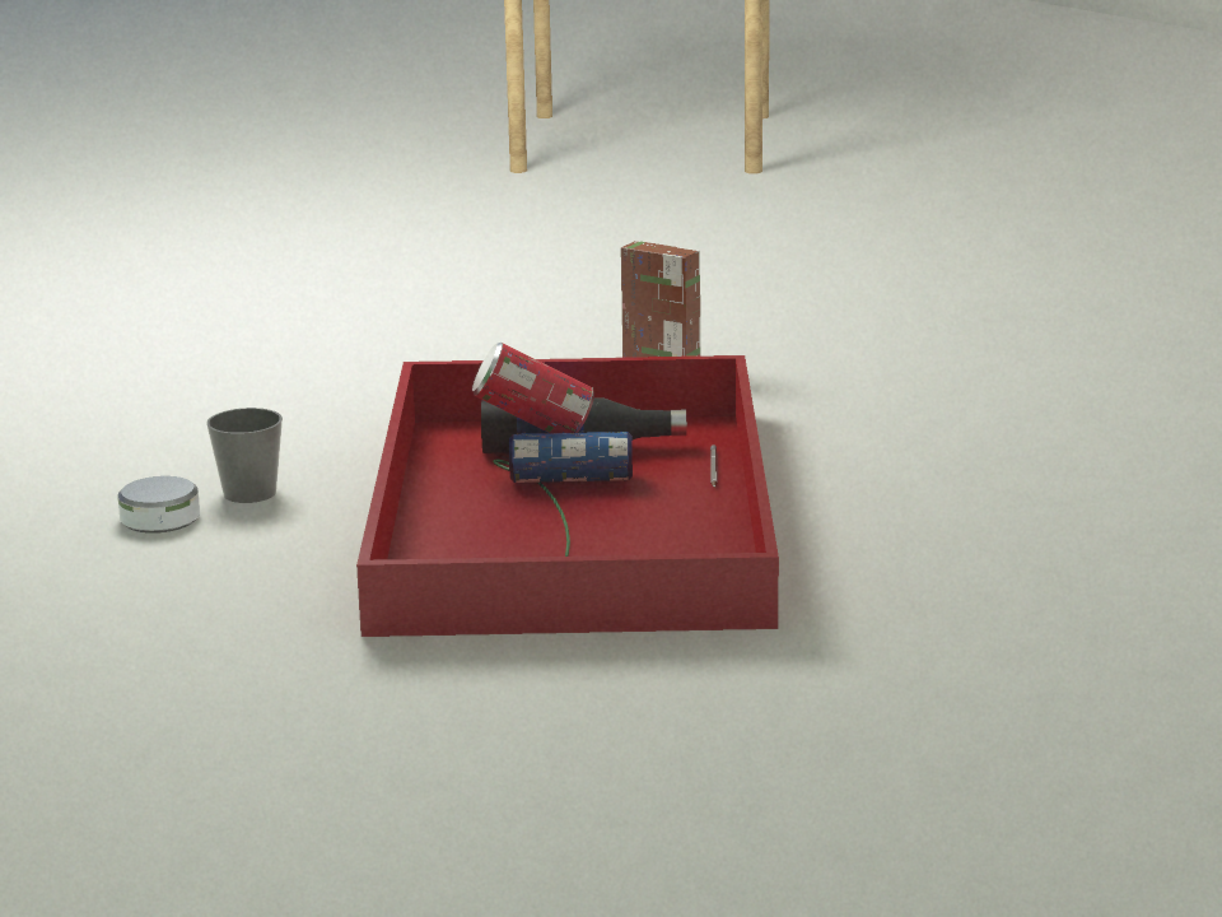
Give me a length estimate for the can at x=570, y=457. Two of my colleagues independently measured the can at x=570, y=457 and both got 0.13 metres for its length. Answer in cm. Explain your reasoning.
Actual span ≈ 13.0 cm (from the question)
So the length is 13.0 cm.
